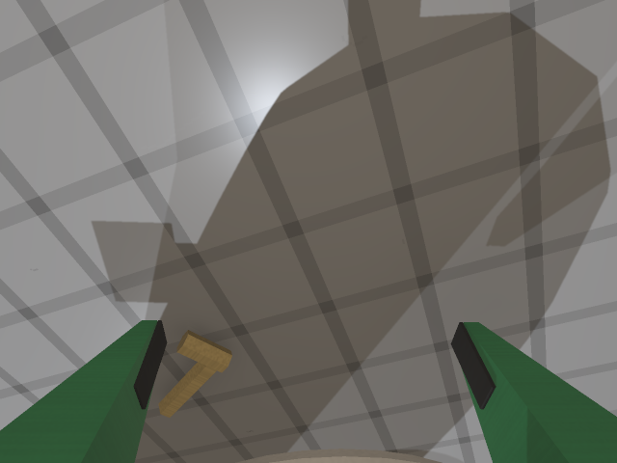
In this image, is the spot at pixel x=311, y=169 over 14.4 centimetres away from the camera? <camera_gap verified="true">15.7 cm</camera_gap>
Yes.

